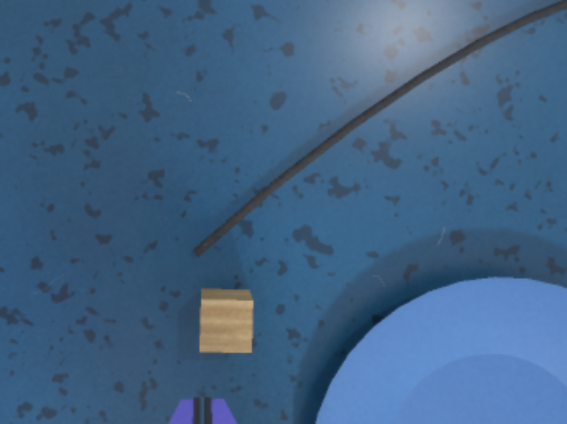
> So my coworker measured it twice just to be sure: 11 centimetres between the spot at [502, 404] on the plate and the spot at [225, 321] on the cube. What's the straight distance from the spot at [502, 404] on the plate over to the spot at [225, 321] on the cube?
11 centimetres
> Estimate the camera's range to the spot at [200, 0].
~19.6 centimetres
